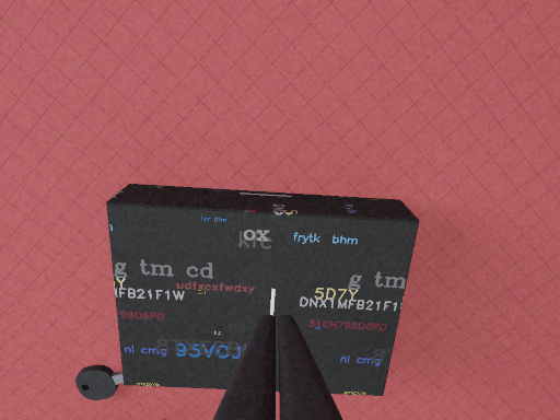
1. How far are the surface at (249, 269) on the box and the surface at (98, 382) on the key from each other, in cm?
12 cm
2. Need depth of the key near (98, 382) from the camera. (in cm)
20 cm
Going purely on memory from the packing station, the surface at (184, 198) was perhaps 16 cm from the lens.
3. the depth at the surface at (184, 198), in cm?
15 cm
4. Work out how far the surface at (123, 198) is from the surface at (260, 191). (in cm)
6 cm
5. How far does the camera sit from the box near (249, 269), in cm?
15 cm
